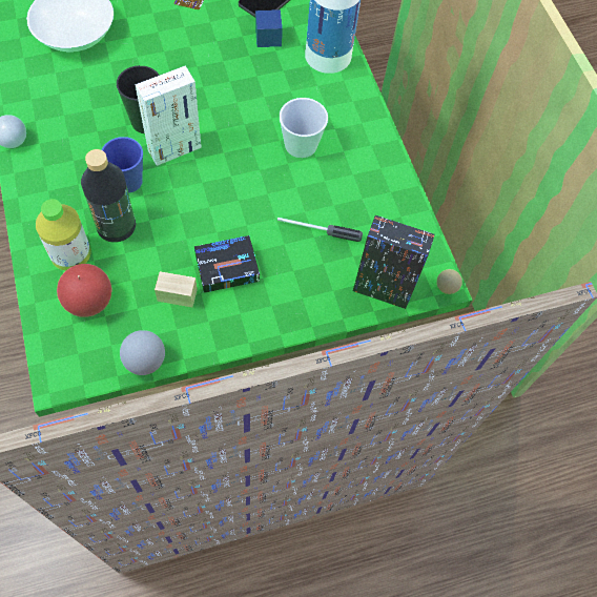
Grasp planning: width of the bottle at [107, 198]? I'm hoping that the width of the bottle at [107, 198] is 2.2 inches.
About 2.4 inches.
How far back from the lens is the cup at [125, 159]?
About 51.8 inches.
